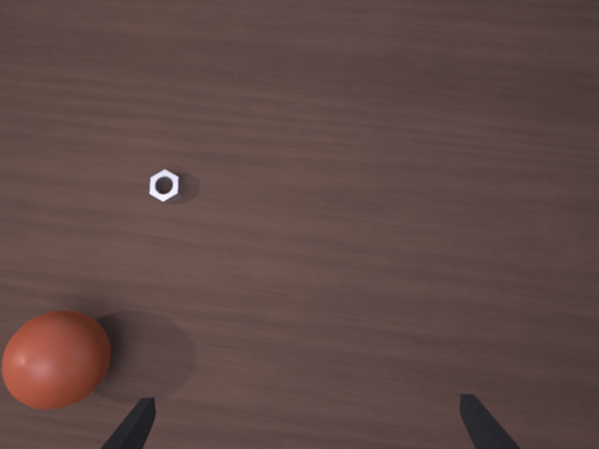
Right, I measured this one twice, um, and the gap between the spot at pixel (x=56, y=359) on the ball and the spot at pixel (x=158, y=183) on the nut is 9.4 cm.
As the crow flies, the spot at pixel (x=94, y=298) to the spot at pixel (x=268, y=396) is 10.2 cm.
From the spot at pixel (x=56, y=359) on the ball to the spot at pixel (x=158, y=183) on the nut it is 9.4 cm.
